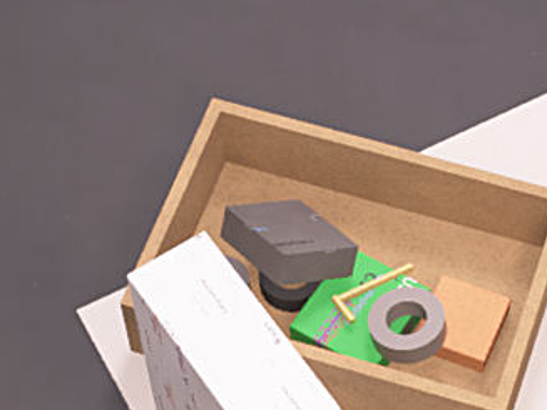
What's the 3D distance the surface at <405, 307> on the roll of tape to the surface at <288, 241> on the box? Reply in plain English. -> They're about 0.1 m apart.
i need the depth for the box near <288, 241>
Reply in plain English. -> That's 1.44 m.
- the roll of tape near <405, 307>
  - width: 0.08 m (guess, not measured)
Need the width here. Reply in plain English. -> The roll of tape near <405, 307>: about 0.06 m.
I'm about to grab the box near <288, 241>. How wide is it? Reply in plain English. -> The box near <288, 241>: about 0.09 m.
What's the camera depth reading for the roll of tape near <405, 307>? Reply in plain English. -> Around 1.45 m.
